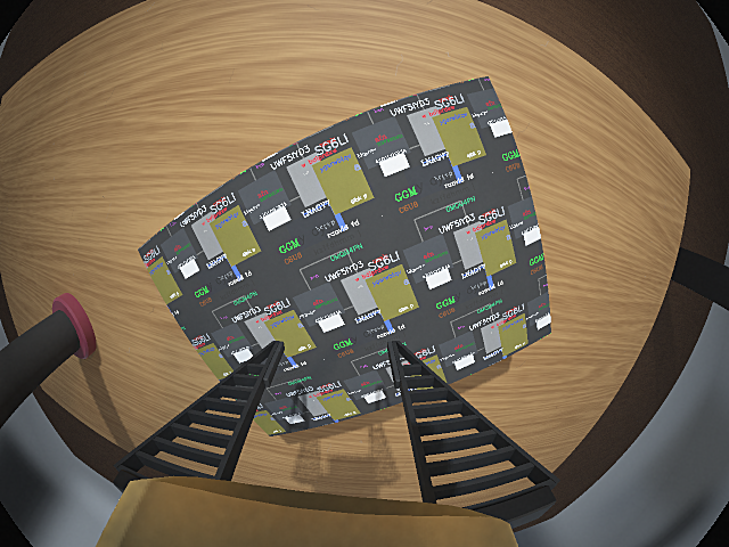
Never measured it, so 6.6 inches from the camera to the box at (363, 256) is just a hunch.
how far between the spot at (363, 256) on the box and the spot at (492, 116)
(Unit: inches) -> Around 4.2 inches
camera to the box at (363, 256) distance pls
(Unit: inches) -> Around 5.5 inches
